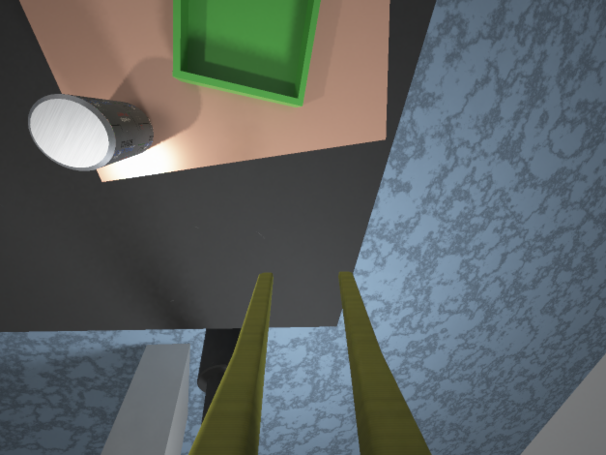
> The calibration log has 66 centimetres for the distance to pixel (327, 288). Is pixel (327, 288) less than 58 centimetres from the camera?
nope
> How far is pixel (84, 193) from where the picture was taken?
45 centimetres
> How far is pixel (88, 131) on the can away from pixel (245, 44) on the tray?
28 centimetres
